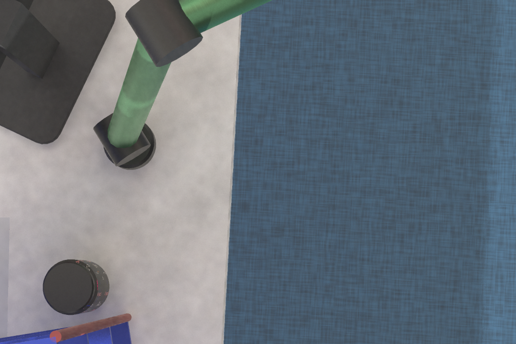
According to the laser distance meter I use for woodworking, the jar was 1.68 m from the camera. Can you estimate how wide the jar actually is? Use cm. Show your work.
Distance ≈ 168.0 cm (as stated)
Edges: (75, 259), (75, 314)
Apparent size = 314 - 259 = 55 px
Focal length ≈ 1340 px
Physical size = distance × apparent size / focal length = 168.0 × 55 / 1340 = 6.9 cm
